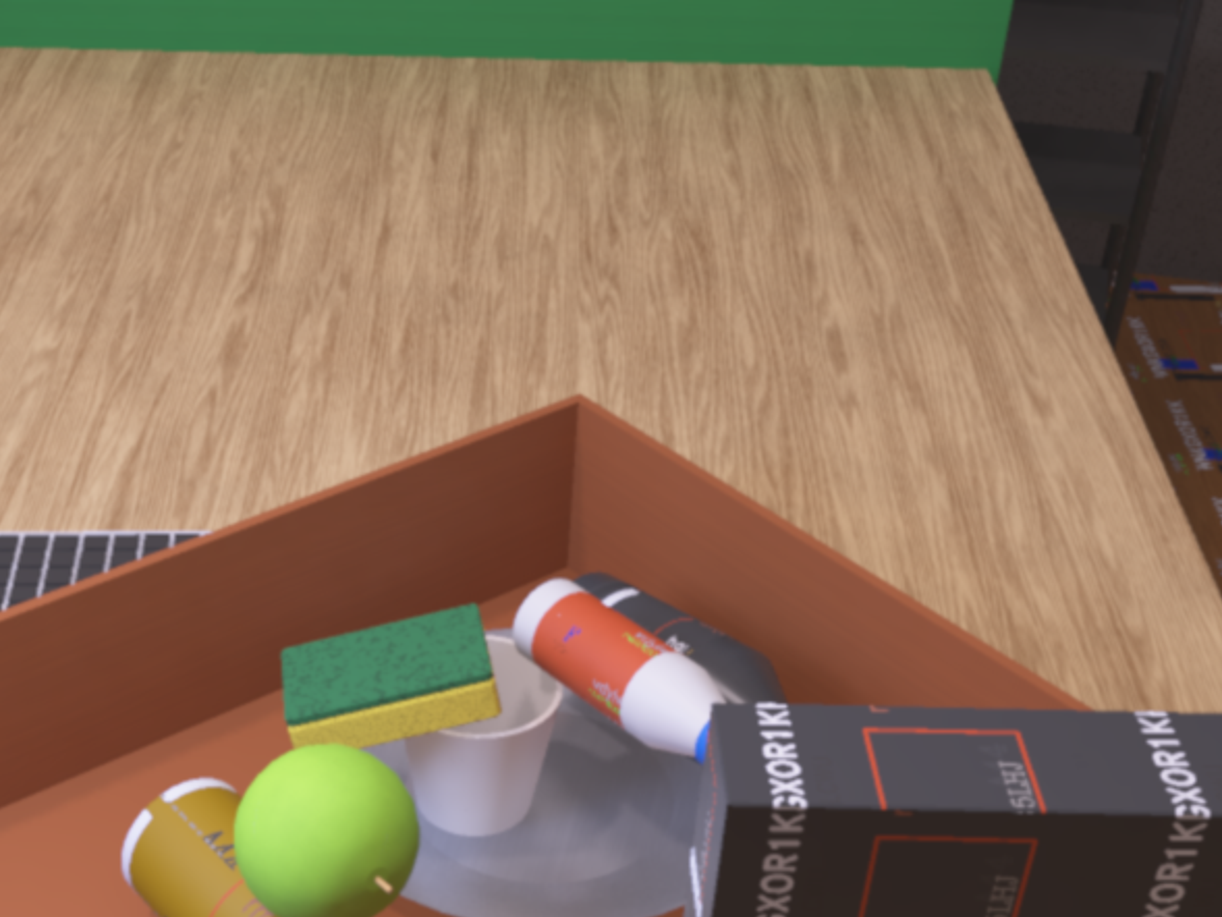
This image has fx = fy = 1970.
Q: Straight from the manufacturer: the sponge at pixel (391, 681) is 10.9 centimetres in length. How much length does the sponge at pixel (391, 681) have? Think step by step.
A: True span: about 10.9 cm (given)
Answer: 10.9 cm
